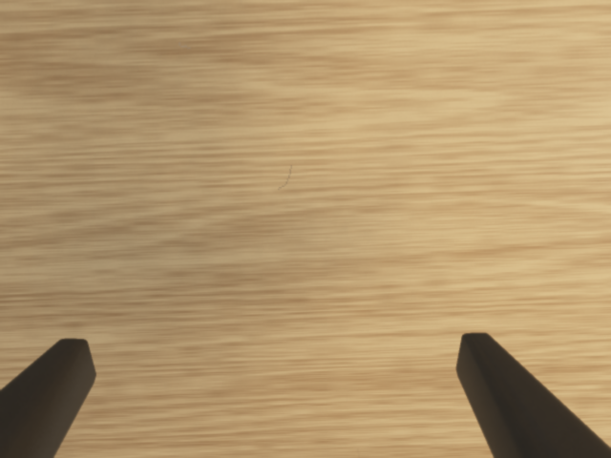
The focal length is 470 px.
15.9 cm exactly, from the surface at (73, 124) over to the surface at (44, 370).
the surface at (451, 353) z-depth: 26.7 cm
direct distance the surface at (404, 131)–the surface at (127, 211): 13.7 cm
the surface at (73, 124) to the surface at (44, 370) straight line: 15.9 cm
